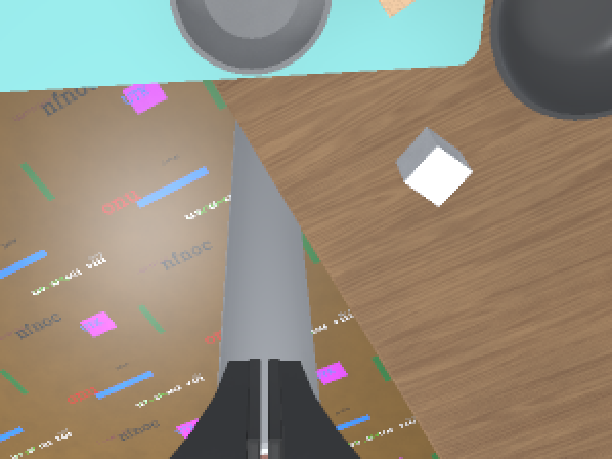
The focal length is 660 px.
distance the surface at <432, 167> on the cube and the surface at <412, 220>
Around 55 millimetres
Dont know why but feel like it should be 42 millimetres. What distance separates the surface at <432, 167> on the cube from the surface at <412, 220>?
Around 55 millimetres
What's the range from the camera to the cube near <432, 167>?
Around 356 millimetres
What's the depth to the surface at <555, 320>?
Around 451 millimetres
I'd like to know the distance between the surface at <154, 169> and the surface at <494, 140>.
Around 848 millimetres
